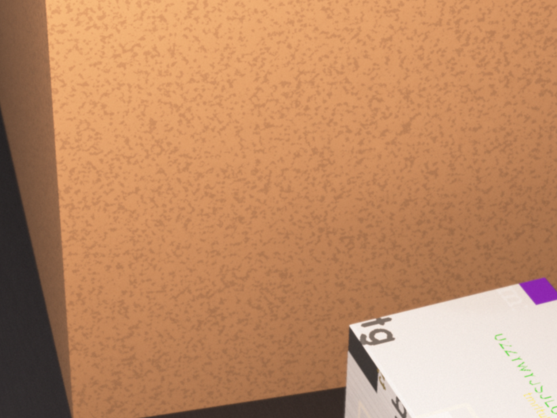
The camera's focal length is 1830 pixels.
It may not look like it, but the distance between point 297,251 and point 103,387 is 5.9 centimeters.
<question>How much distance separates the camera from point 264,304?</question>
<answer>44.8 centimeters.</answer>
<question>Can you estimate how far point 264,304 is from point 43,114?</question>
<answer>It comes to 7.2 centimeters.</answer>
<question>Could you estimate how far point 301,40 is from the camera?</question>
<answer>That's 40.7 centimeters.</answer>
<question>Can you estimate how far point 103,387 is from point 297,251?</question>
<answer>It's 5.9 centimeters, as stated.</answer>
